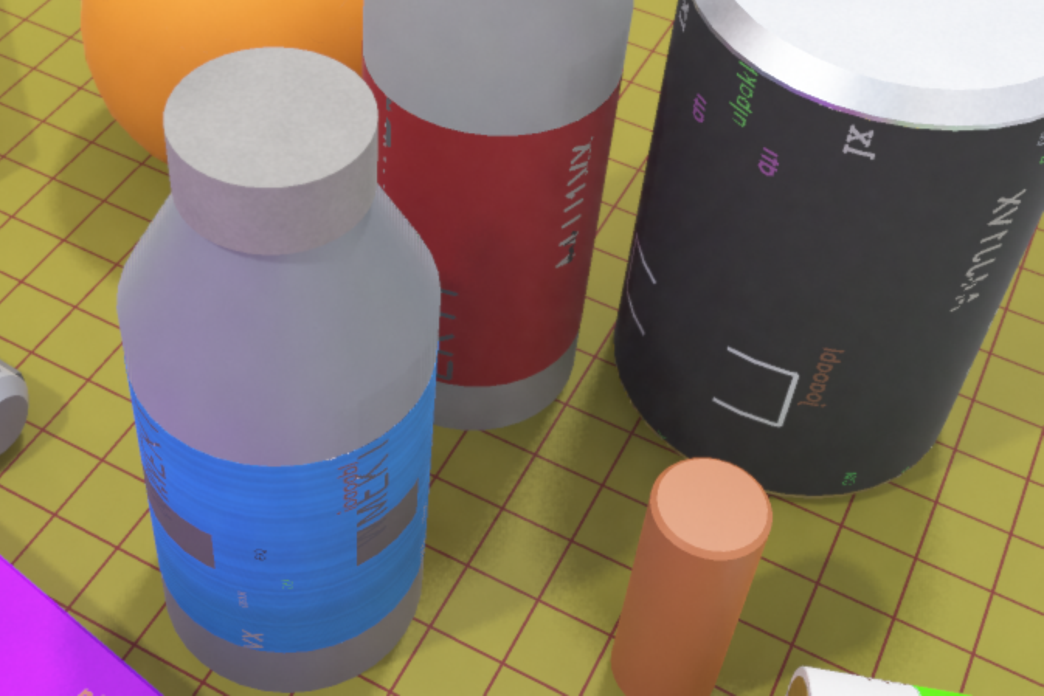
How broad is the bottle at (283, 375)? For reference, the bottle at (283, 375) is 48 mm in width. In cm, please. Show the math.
Real size ≈ 4.8 cm (as stated)
So the width is 4.8 cm.
